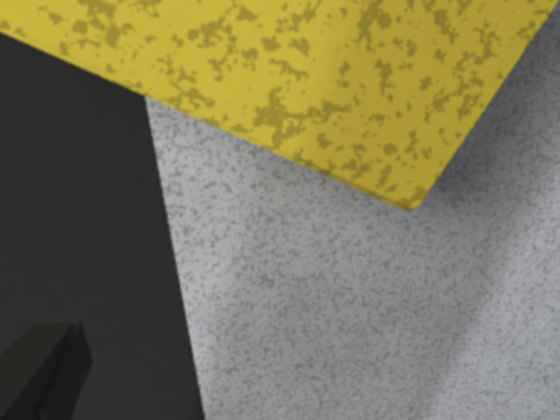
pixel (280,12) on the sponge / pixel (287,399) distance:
148 millimeters
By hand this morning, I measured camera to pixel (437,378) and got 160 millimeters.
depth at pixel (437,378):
160 millimeters
